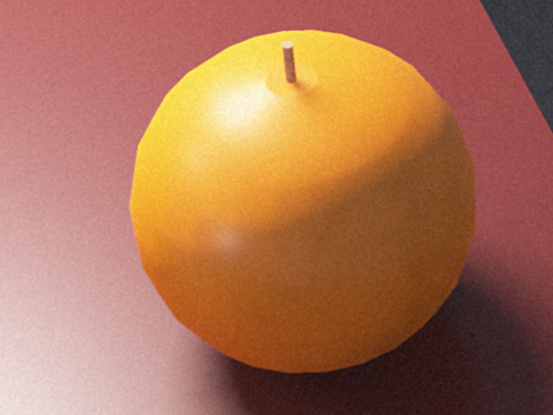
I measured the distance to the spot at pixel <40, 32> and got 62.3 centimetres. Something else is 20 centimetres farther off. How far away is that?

82.3 centimetres

